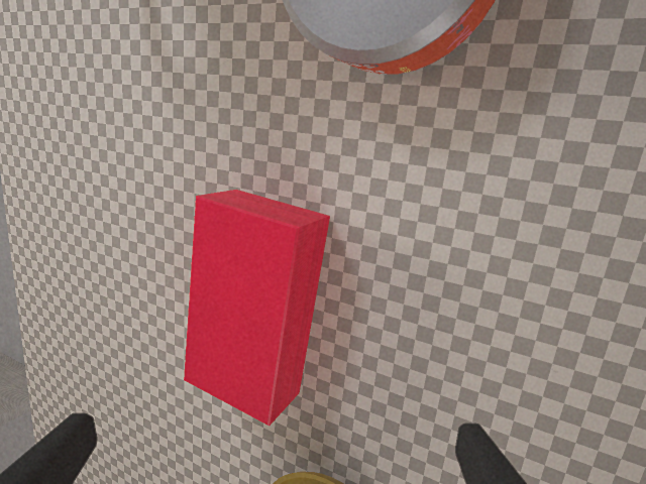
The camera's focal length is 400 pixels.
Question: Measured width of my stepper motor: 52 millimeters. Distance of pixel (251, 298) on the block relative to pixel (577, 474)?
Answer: I'd say 168 millimeters.

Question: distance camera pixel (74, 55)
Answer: The camera is 264 millimeters from pixel (74, 55).

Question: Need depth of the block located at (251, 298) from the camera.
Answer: 197 millimeters or so.

